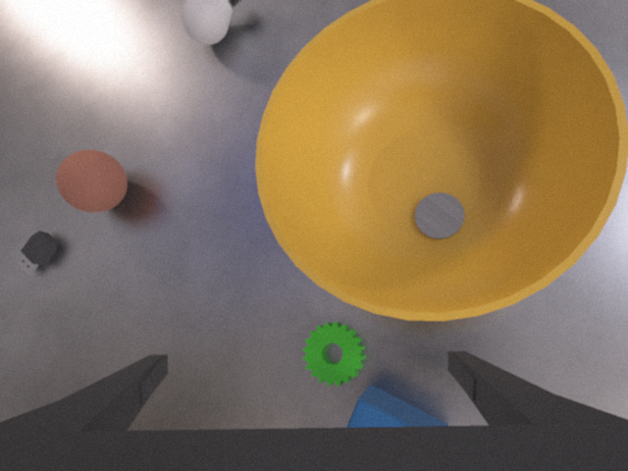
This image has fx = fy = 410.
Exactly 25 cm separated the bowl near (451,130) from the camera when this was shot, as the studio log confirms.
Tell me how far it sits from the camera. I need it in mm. 250 millimetres.
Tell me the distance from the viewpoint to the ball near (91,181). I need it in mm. 275 millimetres.
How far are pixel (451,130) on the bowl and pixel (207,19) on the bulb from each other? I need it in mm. 189 millimetres.
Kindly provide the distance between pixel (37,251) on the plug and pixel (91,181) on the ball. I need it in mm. 86 millimetres.
